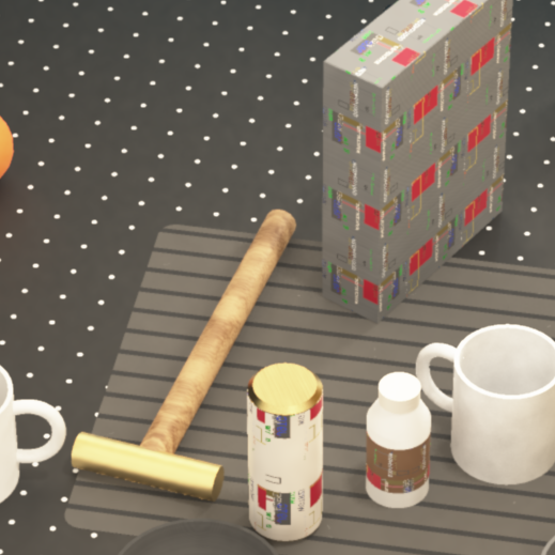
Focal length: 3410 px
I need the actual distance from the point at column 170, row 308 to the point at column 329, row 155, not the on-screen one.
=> Estimated: 0.19 meters.
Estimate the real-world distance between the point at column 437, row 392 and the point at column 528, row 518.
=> I'd say 0.13 meters.
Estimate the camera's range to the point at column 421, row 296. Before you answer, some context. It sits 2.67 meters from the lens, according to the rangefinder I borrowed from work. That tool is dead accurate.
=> According to the information above, 2.67 meters.
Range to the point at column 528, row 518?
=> That's 2.48 meters.
